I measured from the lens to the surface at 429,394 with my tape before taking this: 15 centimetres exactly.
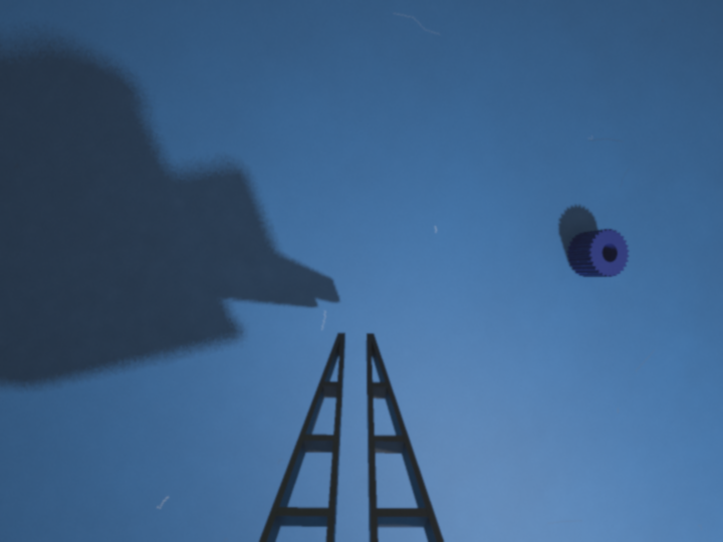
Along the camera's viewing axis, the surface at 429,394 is 15 centimetres out.
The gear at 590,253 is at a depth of 15 centimetres.
